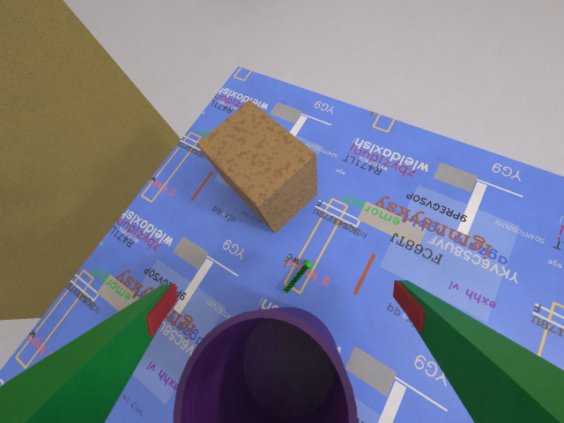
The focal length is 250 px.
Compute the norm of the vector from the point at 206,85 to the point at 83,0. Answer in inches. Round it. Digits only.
54

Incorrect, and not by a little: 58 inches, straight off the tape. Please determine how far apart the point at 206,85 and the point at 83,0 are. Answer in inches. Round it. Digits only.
58

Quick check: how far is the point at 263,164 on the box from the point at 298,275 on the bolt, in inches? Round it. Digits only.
4

